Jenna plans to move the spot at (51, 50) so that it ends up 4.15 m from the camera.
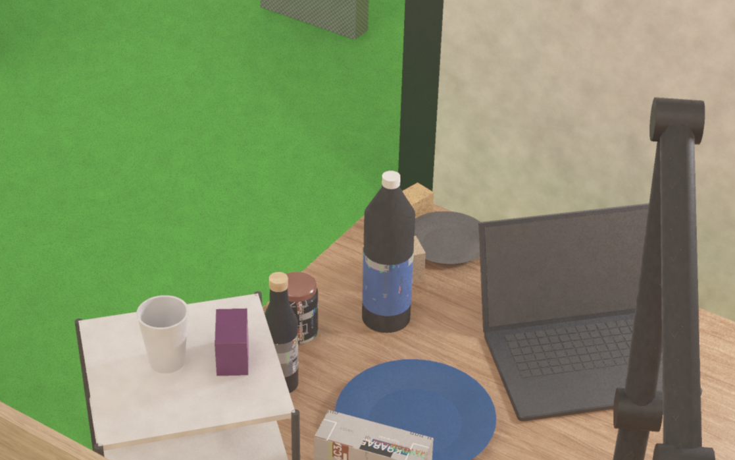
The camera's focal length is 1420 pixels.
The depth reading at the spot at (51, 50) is 4.96 m.
